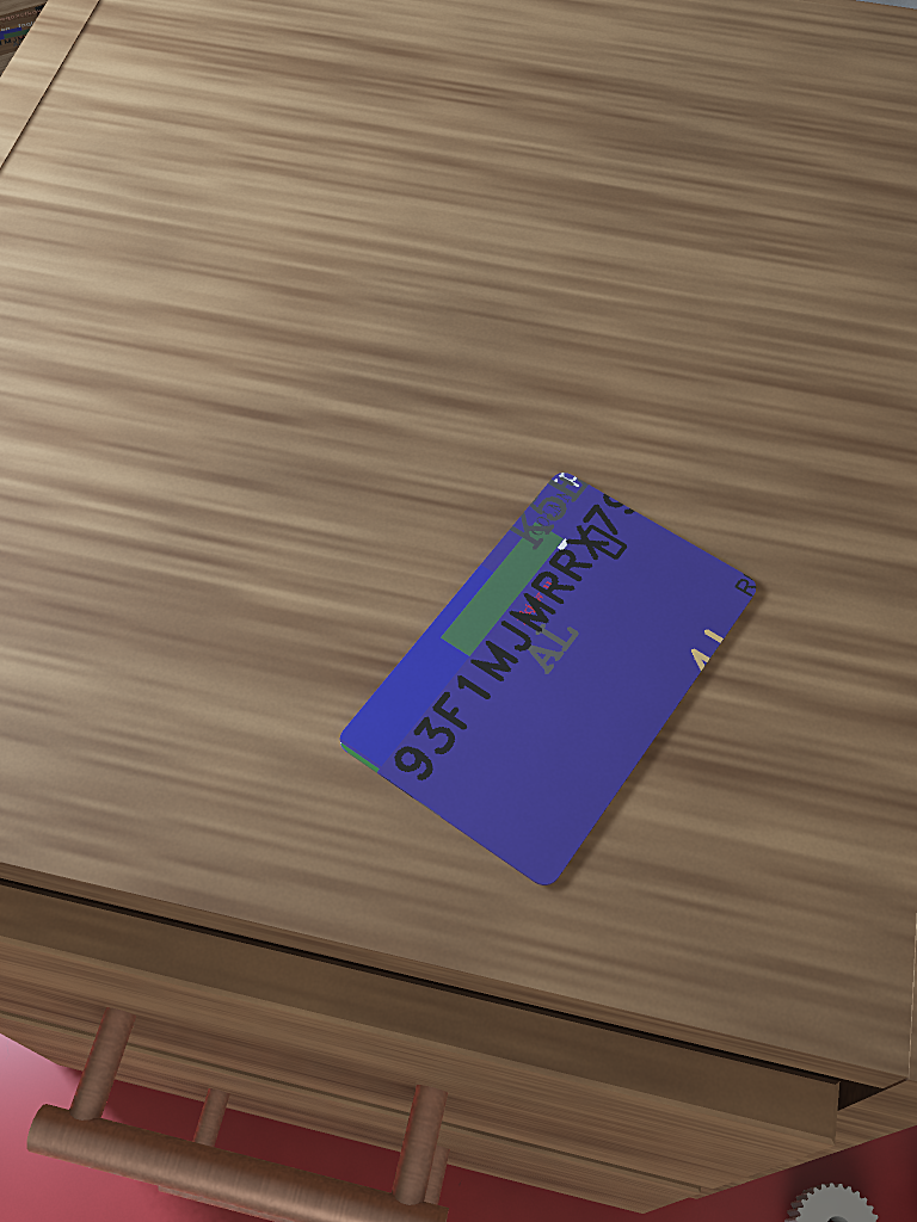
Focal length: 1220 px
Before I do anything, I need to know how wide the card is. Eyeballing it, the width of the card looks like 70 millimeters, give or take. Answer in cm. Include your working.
Distance from the camera ~ 26.4 cm
Edge pixels: (453, 599), (654, 738)
Apparent span = sqrt((654 - 453)**2 + (738 - 599)**2) = 244 px
Actual span = distance from the camera * apparent span / focal length = 26.4 * 244 / 1220 = 5.3 cm
